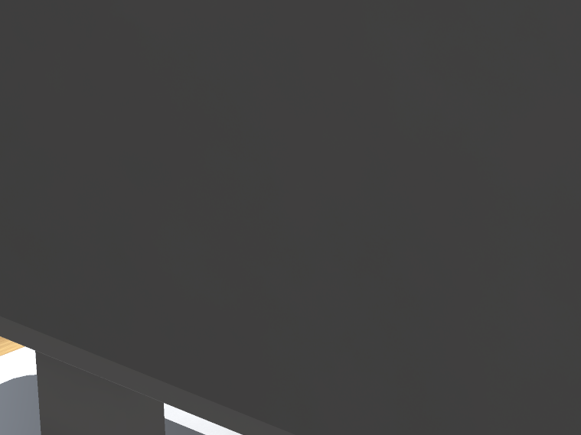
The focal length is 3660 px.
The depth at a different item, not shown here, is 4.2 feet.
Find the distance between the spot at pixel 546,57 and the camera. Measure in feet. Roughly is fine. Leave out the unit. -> 5
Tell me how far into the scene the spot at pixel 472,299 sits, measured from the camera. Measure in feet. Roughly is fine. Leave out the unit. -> 5
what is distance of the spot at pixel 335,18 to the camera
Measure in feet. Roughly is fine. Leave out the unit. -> 5
